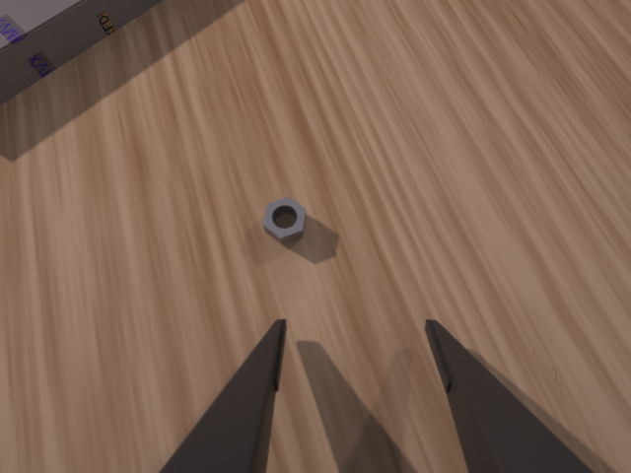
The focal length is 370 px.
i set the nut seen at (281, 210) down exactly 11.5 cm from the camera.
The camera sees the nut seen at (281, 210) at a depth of 11.5 cm.
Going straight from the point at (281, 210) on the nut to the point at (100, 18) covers 10.3 cm.
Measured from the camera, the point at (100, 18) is 13.8 cm away.
